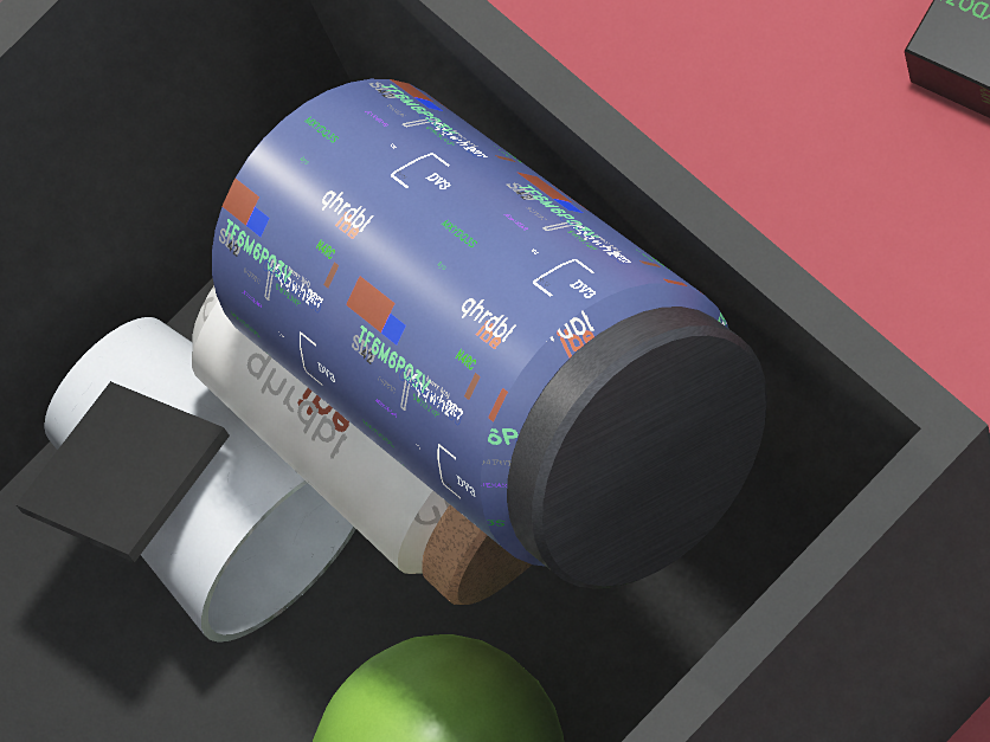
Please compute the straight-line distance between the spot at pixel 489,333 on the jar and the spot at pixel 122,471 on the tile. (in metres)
Straight line: 0.22 meters.
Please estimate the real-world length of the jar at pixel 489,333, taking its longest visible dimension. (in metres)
I'd put the jar at pixel 489,333 at 0.17 meters.
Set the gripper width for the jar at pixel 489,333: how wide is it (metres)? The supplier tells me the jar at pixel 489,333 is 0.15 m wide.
No need to estimate: it's 0.15 meters.
